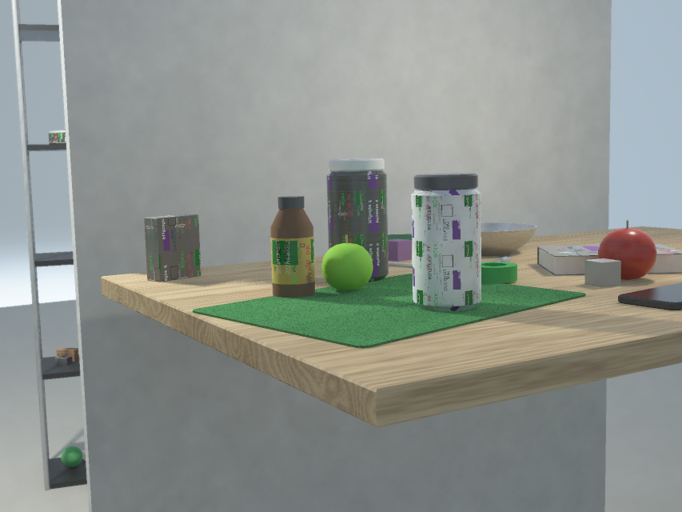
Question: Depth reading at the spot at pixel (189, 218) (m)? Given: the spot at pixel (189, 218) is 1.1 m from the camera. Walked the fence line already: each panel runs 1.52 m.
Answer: 1.1m.

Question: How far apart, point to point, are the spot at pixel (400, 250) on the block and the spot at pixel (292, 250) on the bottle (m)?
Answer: About 0.337m.

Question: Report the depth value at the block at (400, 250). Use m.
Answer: About 1.221m.

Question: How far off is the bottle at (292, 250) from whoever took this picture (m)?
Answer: About 0.913m.

